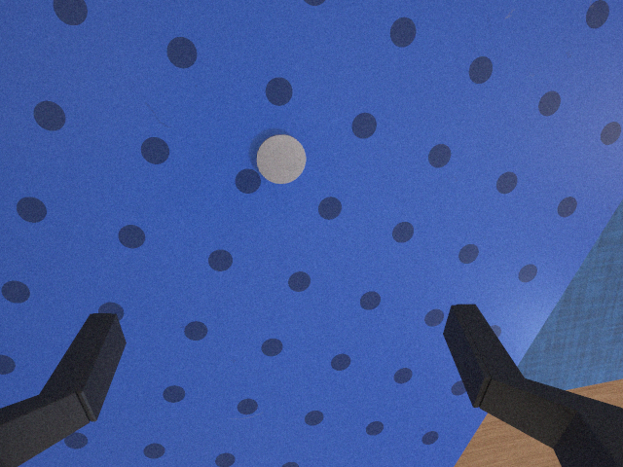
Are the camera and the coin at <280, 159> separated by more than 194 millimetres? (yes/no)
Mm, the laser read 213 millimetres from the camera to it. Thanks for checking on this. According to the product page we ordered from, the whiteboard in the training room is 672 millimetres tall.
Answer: Yes
